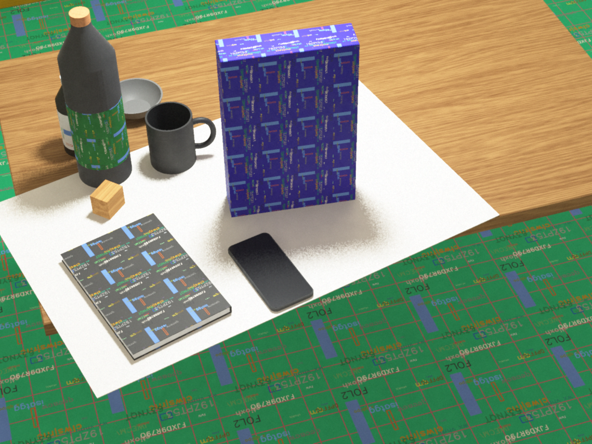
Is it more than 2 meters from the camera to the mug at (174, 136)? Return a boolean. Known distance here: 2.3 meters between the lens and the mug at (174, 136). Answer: True
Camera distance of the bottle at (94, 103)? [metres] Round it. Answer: It's 2.2 meters away.
